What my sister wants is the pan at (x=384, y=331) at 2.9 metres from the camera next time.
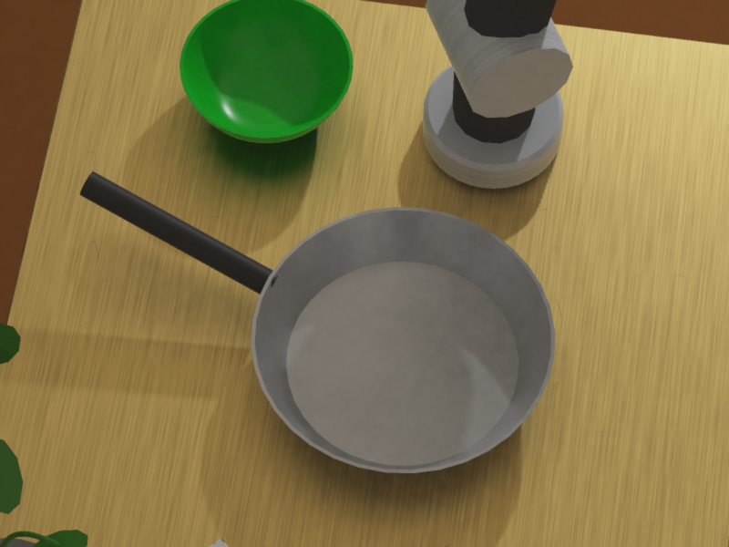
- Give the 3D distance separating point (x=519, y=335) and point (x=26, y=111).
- ~1.32 metres
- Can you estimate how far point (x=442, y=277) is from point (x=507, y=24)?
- Around 0.23 metres.
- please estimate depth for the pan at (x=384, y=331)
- About 2.52 metres from the camera.
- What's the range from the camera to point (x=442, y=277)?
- Looks like 2.55 metres.
